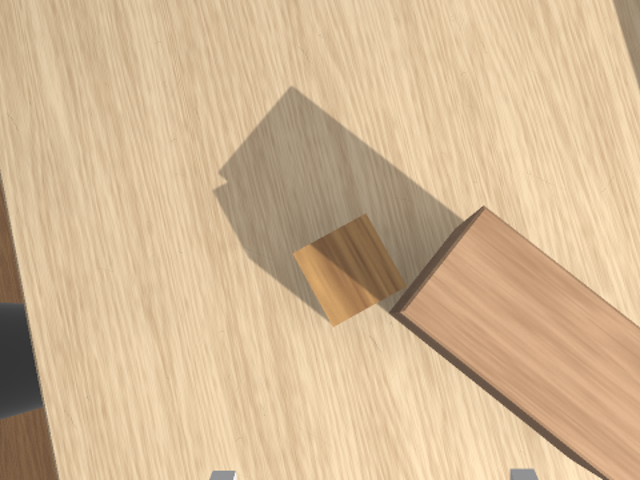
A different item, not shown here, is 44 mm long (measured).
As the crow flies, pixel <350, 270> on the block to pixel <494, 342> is 81 mm.
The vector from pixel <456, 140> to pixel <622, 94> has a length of 98 mm.
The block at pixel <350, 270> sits 338 mm from the camera.
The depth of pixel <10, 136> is 395 mm.
